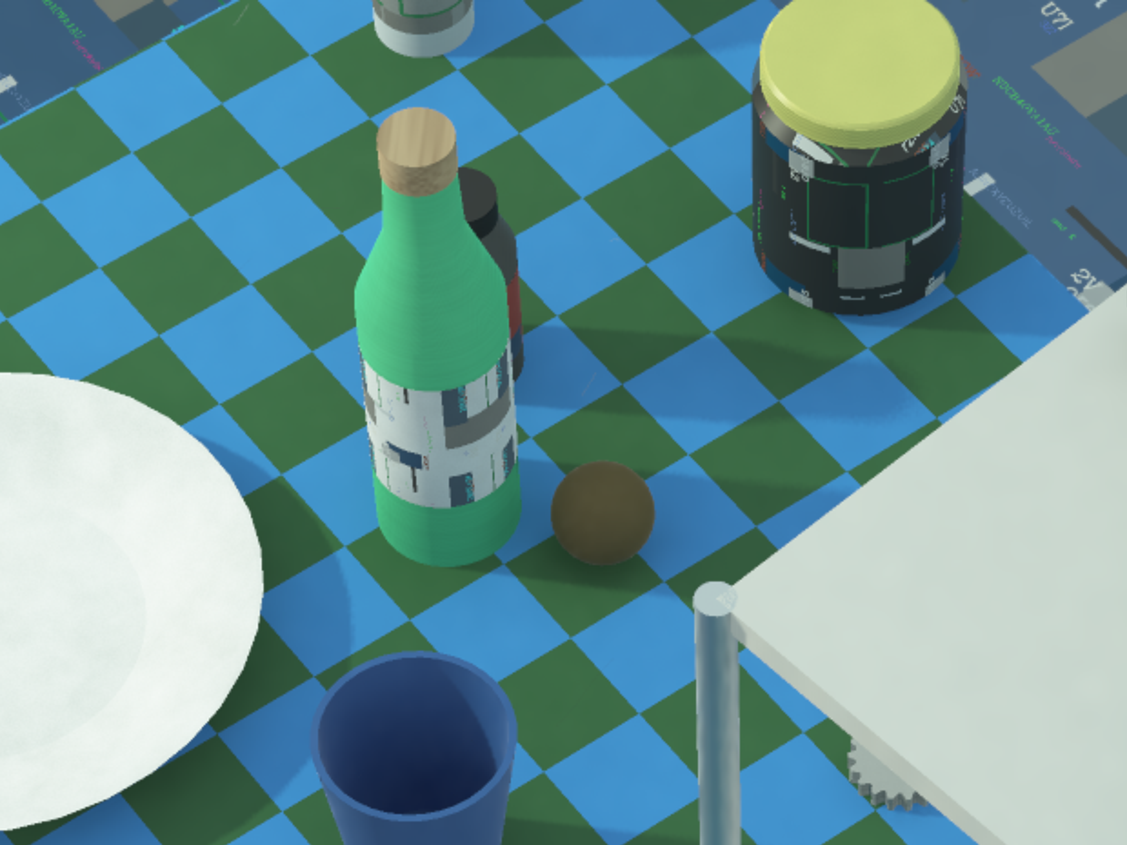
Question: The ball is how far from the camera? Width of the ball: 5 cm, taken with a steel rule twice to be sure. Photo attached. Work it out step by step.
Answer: True span ≈ 5.0 cm (from the question)
Opposite edges: (551, 512), (653, 512)
Span in pixels = 653 - 551 = 102 px
Focal length ≈ 5100 px
Depth = focal length × true span / span in pixels = 5100 × 5.0 / 102 = 250.0 cm
